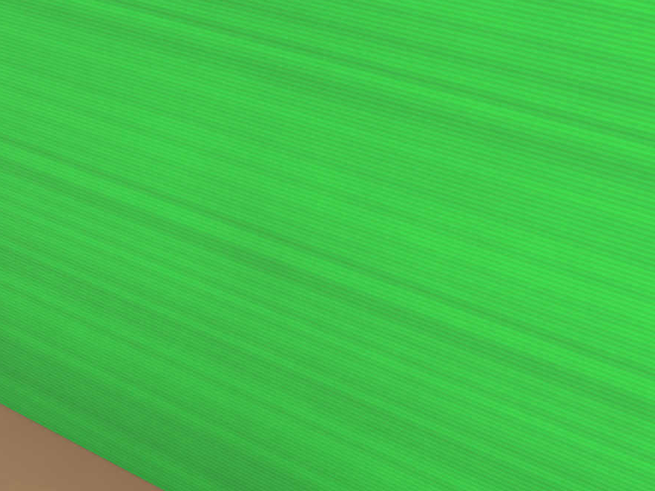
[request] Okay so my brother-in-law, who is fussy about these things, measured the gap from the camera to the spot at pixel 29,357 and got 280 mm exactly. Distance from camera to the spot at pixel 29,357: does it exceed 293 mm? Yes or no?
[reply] no
